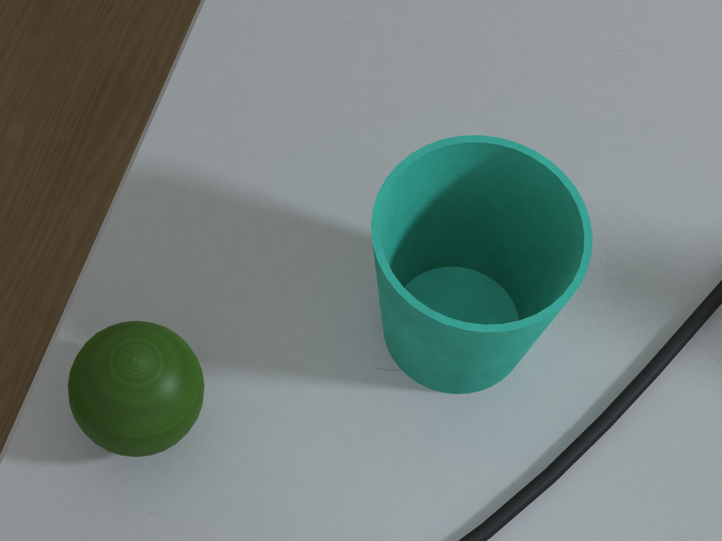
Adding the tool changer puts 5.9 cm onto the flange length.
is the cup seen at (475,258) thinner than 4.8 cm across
No
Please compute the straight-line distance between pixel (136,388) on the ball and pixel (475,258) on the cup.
15.2 cm or so.
